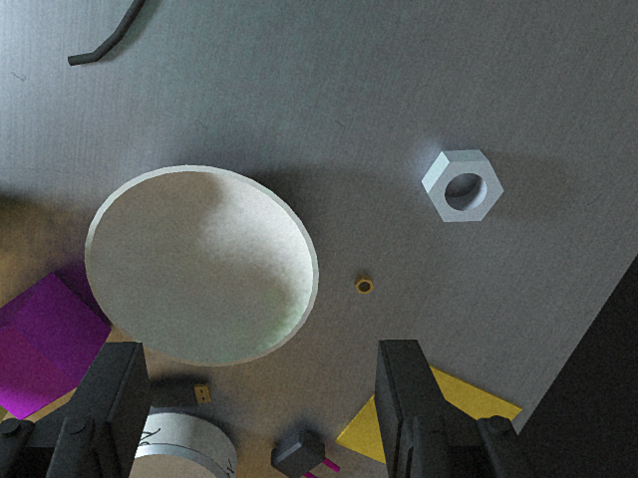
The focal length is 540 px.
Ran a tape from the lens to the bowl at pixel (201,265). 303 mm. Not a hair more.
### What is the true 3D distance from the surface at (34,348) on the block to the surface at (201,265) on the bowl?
~97 mm.

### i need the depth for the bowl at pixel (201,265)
303 mm.

